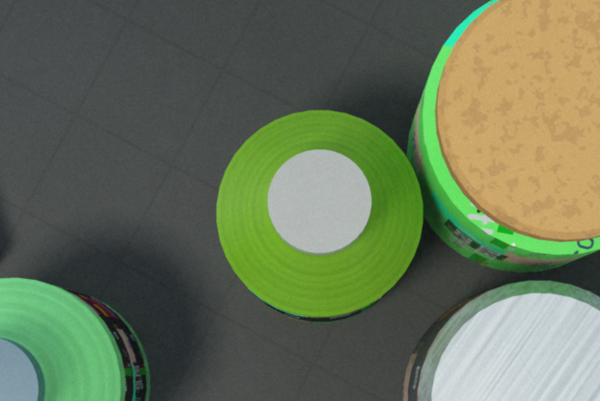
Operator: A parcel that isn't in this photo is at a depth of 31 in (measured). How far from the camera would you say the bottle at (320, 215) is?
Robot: Roughly 21.3 in.
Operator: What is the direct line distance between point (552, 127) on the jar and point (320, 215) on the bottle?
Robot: ~2.8 in
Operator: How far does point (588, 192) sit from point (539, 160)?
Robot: Roughly 0.7 in in a straight line.
